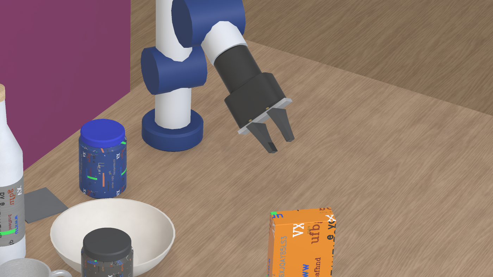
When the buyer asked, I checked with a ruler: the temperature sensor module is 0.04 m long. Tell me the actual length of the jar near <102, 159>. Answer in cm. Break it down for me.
Depth ≈ 281.7 cm
Opposite edges: (102, 118), (102, 198)
Apparent span = 198 - 118 = 80 px
Focal length ≈ 1700 px
Physical span = depth · apparent span / focal length = 281.7 · 80 / 1700 = 13.3 cm
